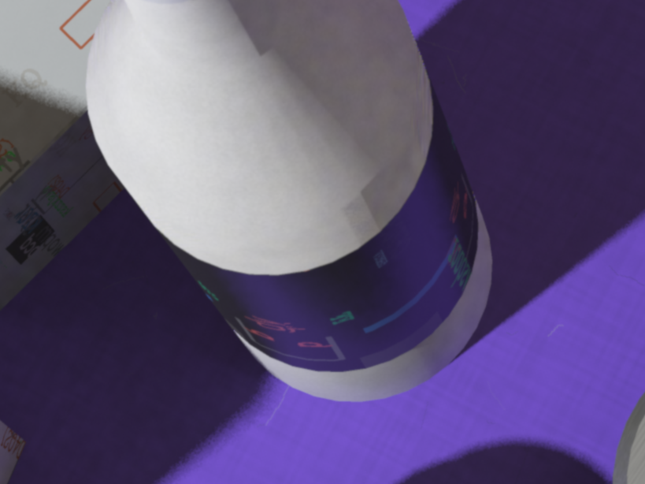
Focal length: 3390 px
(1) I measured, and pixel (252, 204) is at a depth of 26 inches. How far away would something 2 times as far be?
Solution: 52 inches.
